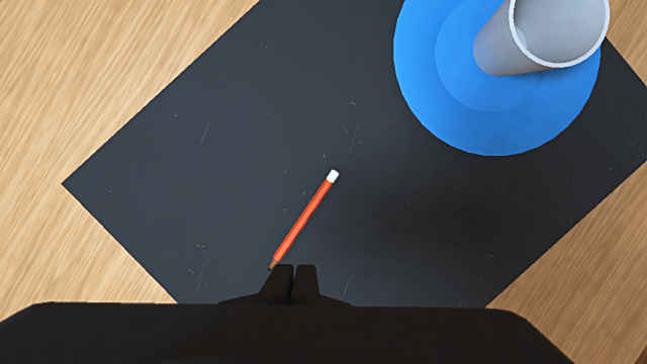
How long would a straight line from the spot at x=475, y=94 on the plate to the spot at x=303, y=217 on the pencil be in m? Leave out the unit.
0.192
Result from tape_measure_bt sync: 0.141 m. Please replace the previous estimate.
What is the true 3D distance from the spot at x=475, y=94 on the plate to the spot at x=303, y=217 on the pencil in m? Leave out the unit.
0.141
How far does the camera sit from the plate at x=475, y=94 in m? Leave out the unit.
0.277
